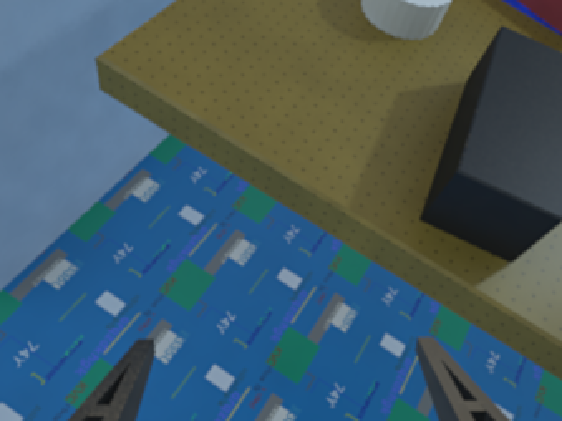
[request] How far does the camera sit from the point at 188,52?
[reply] The point at 188,52 has a depth from the camera of 30.1 cm.
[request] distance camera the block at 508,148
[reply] The camera sees the block at 508,148 at a depth of 24.4 cm.
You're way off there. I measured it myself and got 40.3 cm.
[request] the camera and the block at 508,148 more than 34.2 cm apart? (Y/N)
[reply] Y
